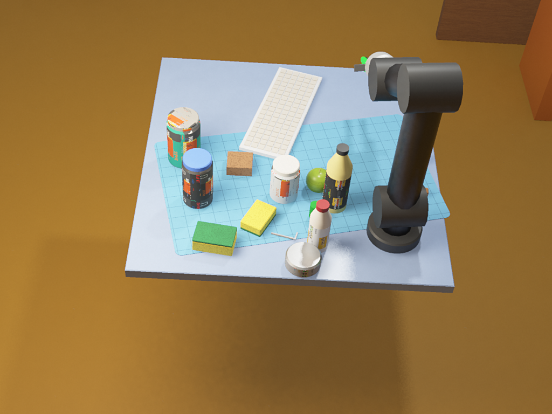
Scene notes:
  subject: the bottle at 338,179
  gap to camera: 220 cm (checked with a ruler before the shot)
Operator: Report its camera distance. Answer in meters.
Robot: 2.2 metres.
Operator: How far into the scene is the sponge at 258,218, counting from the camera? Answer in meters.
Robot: 2.23 metres.
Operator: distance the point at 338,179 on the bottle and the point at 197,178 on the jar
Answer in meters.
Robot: 0.36 metres.
